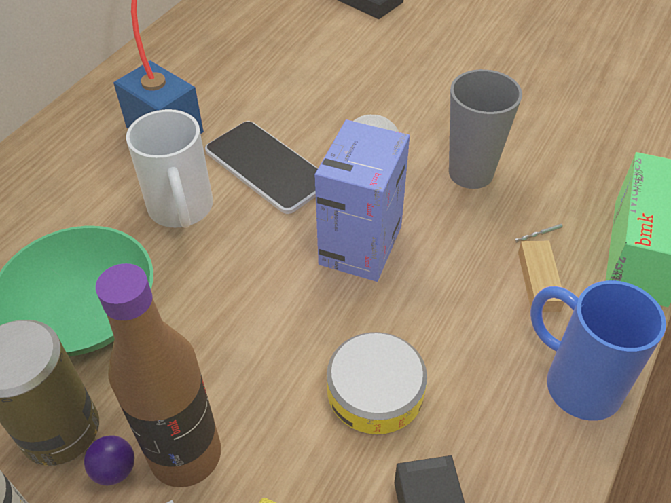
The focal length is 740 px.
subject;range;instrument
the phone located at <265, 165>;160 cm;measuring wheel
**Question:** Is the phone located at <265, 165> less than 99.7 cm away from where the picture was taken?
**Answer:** No.

